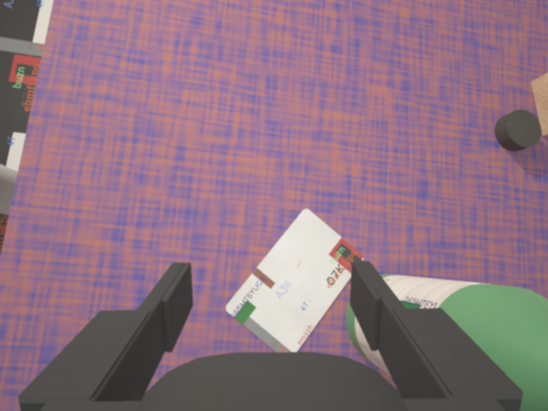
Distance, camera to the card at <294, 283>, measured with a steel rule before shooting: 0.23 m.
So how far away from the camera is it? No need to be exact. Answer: 0.23 m
